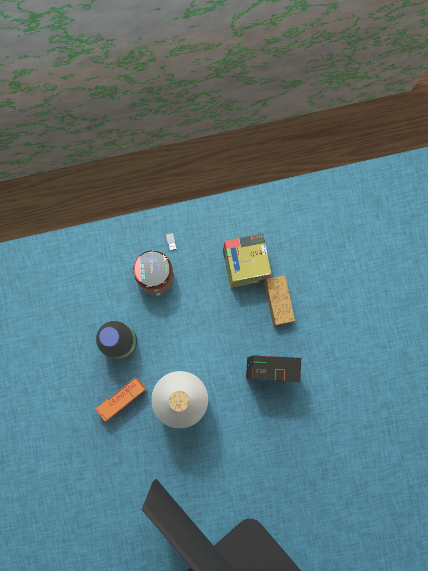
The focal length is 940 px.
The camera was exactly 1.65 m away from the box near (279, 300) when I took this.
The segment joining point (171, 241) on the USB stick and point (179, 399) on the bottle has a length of 0.41 m.
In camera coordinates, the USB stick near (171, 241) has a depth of 1.7 m.
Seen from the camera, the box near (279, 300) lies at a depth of 1.65 m.
